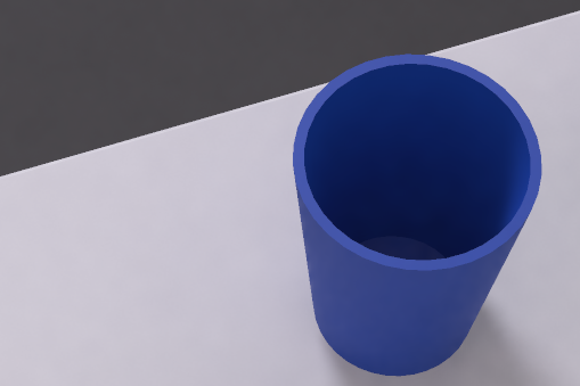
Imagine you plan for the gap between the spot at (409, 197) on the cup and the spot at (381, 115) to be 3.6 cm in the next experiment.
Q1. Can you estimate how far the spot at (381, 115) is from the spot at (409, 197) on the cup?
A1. Just about 4 cm.

